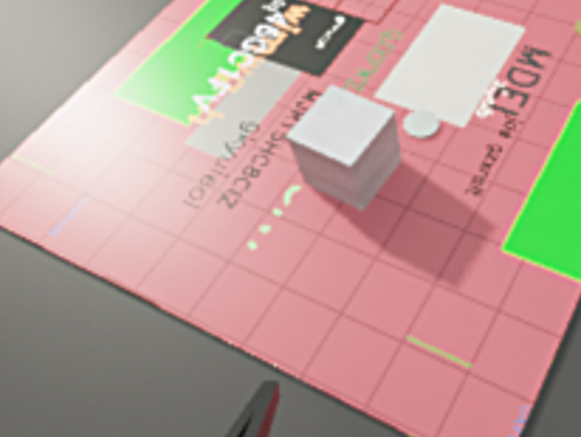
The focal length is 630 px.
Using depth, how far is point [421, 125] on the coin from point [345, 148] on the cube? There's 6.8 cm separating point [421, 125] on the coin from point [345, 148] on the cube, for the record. 6.8 cm
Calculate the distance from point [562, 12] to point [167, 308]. 29.5 cm
